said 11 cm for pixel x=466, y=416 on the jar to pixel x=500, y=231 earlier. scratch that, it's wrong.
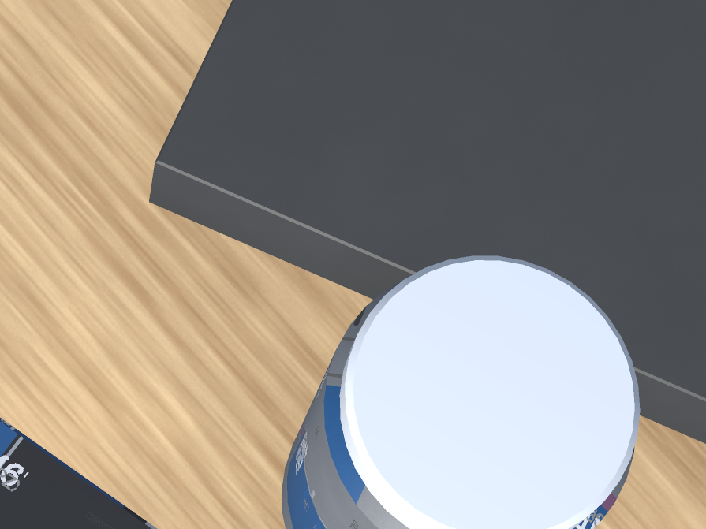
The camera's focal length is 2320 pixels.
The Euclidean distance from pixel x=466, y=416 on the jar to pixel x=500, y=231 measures 13.7 cm.
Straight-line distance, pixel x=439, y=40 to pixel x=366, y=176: 5.6 cm.
